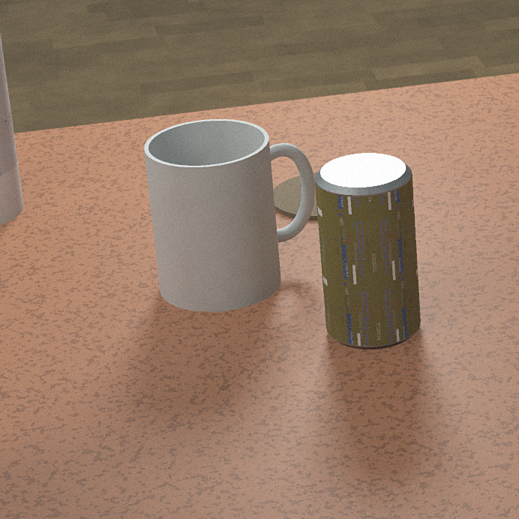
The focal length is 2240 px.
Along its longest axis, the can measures 13 cm.
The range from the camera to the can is 150 cm.
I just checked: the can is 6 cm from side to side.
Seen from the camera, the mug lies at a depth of 146 cm.
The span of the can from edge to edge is 6 cm.
